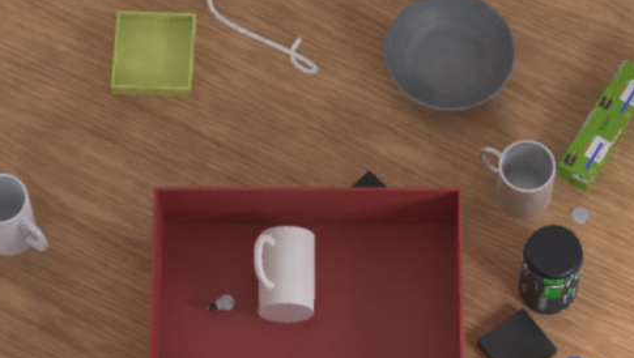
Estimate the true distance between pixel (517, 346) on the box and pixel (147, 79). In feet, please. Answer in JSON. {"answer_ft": 2.1}
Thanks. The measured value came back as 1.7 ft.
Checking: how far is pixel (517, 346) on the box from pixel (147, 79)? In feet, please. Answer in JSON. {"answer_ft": 1.7}
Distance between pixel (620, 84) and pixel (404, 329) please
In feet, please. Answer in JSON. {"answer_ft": 1.2}
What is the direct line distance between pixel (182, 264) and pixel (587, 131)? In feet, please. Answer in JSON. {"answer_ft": 1.5}
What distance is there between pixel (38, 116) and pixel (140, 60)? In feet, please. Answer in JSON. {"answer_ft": 0.4}
